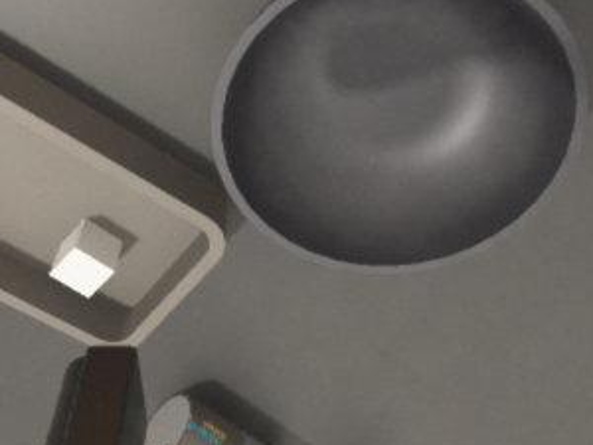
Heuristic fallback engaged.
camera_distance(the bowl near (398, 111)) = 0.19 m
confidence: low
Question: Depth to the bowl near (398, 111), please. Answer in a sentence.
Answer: The bowl near (398, 111) is at a depth of 0.243 m.

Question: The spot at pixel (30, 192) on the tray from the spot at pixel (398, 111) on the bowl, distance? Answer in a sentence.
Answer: From the spot at pixel (30, 192) on the tray to the spot at pixel (398, 111) on the bowl it is 0.127 m.

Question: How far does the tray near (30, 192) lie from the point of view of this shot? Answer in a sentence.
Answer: The z-distance from the camera to the tray near (30, 192) is 0.262 m.

